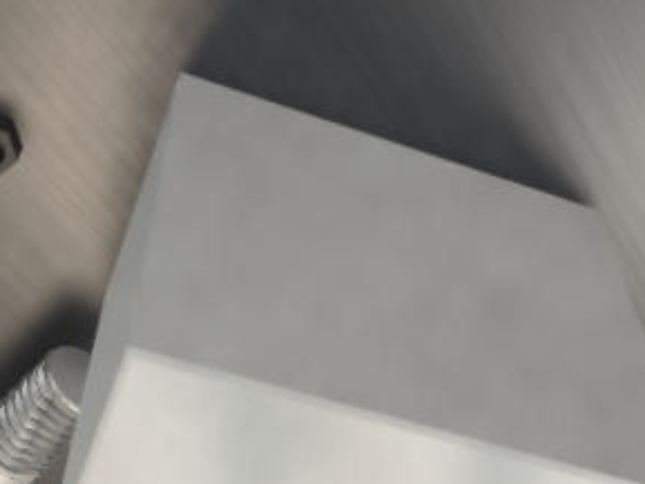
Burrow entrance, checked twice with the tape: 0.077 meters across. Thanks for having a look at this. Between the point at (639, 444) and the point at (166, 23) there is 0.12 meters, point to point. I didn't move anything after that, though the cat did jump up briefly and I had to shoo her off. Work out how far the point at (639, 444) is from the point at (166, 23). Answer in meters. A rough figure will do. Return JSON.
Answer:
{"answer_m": 0.12}
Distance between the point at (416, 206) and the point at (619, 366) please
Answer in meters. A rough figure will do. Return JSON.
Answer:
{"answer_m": 0.05}
